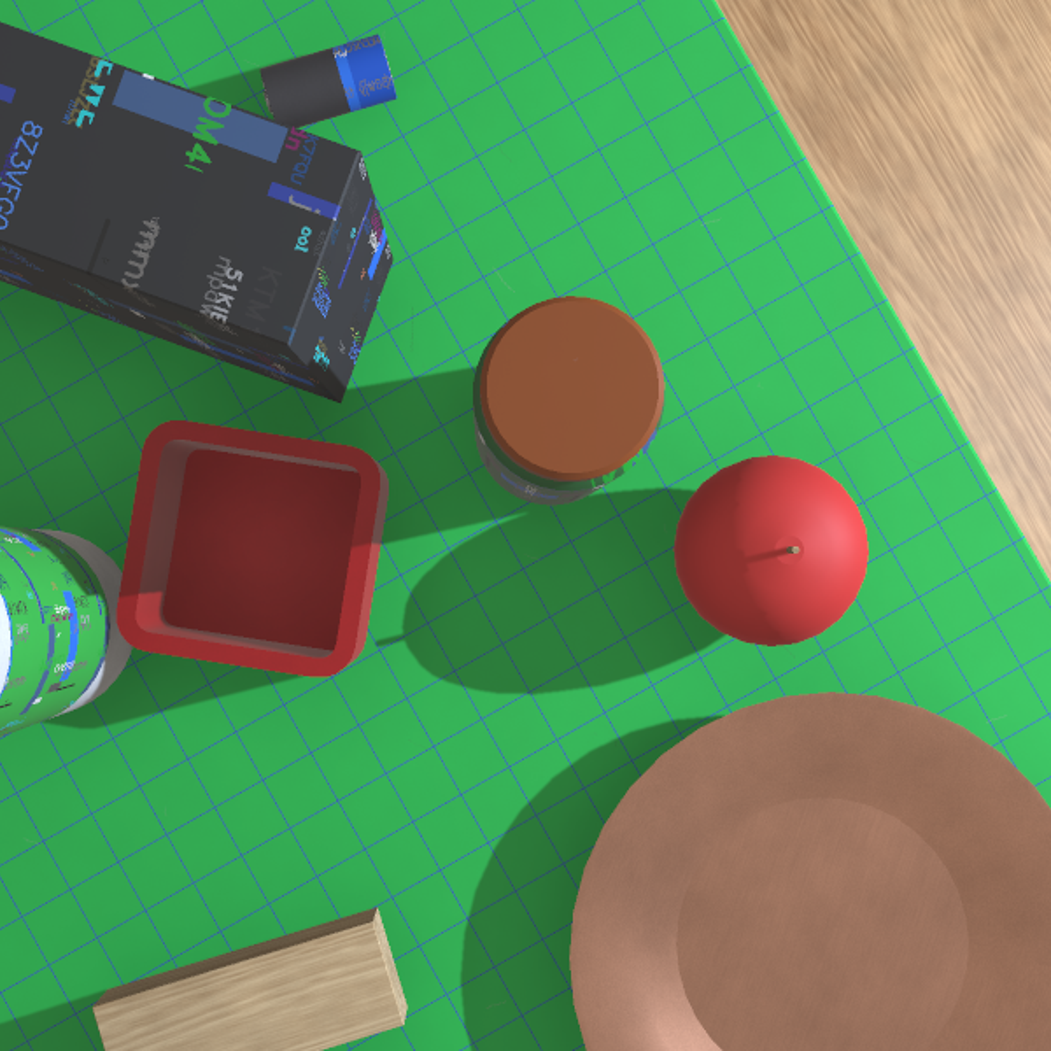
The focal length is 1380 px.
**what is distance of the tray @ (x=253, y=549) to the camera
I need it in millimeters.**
564 mm

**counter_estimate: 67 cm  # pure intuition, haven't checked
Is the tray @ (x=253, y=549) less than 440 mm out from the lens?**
no

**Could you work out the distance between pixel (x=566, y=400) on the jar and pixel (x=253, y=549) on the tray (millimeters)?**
189 mm

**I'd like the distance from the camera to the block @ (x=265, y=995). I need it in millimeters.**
539 mm

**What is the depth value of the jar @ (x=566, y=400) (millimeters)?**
426 mm

